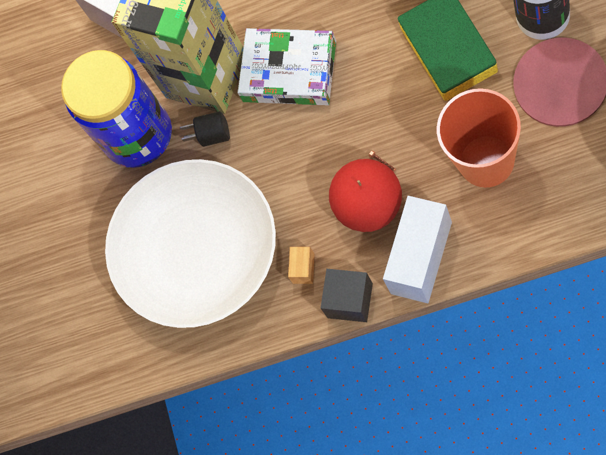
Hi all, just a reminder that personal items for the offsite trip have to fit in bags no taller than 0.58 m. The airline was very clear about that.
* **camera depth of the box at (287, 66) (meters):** 1.66
